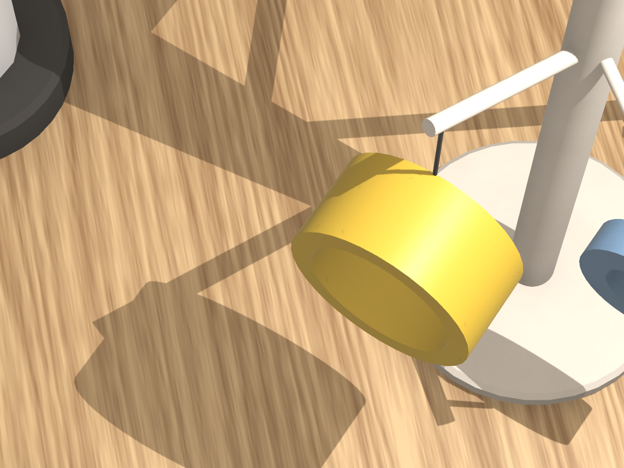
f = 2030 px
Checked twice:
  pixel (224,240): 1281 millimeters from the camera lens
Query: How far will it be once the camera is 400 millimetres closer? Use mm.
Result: 881 millimetres
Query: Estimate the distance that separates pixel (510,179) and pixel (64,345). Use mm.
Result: 298 millimetres
